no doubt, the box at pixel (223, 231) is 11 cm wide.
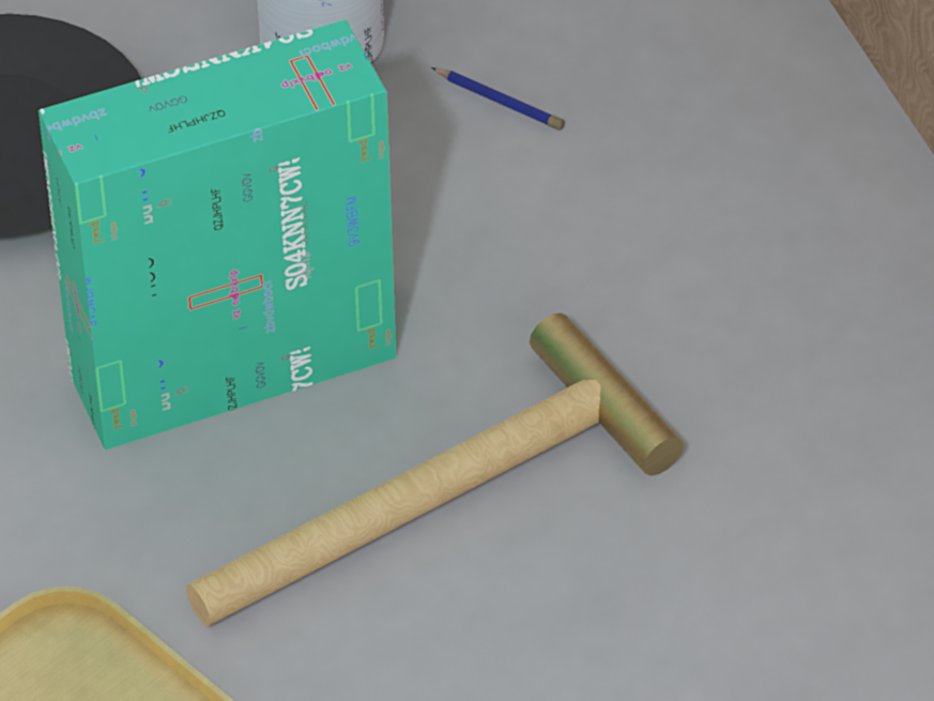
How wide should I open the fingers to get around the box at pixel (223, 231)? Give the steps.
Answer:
True span ≈ 11.0 cm (from the question)
No estimate is needed, so the answer is 11.0 cm.
